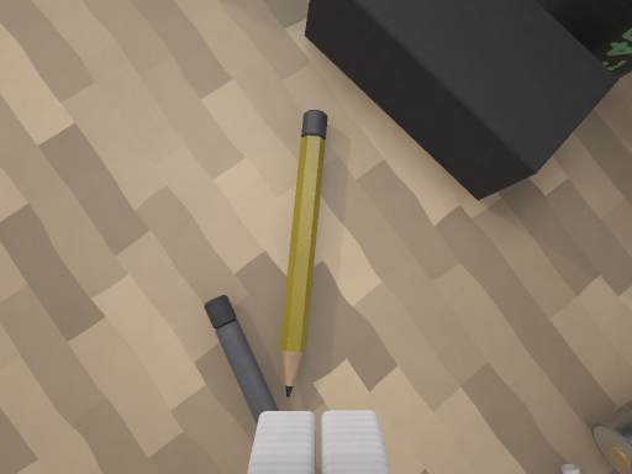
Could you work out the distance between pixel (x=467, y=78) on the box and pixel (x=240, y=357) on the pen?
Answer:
125 mm
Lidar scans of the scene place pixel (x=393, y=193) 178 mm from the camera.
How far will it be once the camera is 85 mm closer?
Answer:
93 mm
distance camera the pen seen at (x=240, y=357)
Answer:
155 mm
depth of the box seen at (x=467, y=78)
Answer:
142 mm
